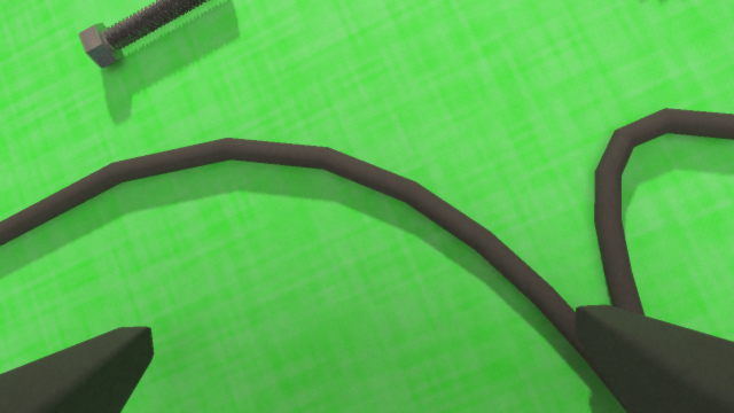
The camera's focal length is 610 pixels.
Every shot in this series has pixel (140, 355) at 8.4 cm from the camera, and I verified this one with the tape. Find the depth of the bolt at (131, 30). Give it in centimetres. 11.1 cm
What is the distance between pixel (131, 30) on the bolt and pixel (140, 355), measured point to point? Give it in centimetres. 6 cm
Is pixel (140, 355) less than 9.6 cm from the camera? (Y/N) Y
